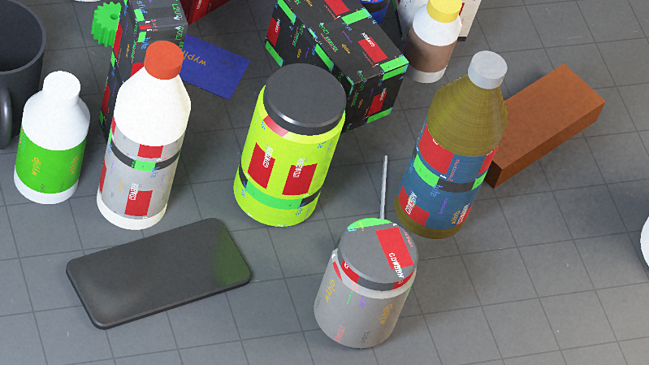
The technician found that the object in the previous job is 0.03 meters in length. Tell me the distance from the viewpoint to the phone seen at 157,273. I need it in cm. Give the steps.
Actual span ≈ 14.7 cm
Opposite edges: (79, 297), (236, 247)
Span in pixels = √((236 − 79)² + (297 − 247)²) = 165 px
Focal length ≈ 2160 px
Distance = focal length × actual span ÷ span in pixels = 2160 × 14.7 ÷ 165 = 192.4 cm
